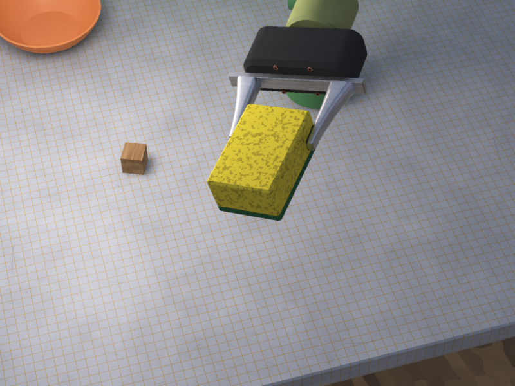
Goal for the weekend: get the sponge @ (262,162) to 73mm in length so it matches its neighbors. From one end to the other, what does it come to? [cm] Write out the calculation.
Distance from the camera ≈ 100.1 cm
Edges: (238, 213), (288, 109)
Apparent span = √((288 − 238)² + (213 − 109)²) = 115 px
Focal length ≈ 1140 px
Real span = distance from the camera × apparent span / focal length = 100.1 × 115 / 1140 = 10.1 cm
